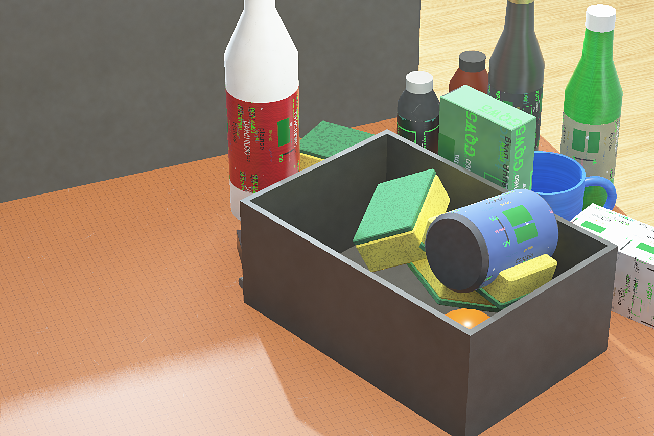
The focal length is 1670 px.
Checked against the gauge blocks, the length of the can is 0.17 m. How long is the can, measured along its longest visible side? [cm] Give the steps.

Physical size = 17.0 cm, as given
So the length is 17.0 cm.
